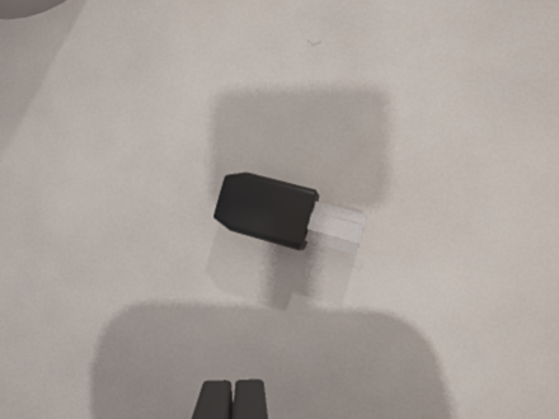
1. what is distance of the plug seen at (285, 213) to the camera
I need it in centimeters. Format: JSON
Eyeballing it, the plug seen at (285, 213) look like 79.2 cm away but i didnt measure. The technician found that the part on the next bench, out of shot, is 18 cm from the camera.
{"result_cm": 11.7}
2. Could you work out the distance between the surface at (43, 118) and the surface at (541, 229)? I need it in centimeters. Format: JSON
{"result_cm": 16.3}
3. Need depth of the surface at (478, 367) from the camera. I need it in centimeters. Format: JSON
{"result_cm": 11.6}
